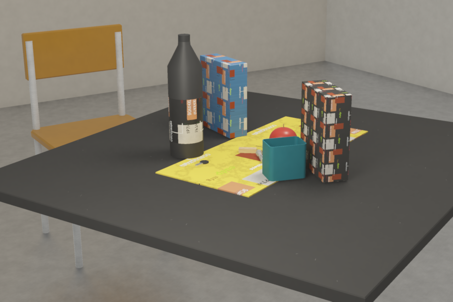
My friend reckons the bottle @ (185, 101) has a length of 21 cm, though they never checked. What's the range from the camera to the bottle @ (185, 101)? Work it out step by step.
Physical span ≈ 31.6 cm
Endpoints: (184, 33), (186, 158)
Span in pixels = √((186 - 184)² + (158 - 33)²) = 125 px
Focal length ≈ 750 px
Distance from the camera = focal length × physical span / span in pixels = 750 × 31.6 / 125 = 189.6 cm
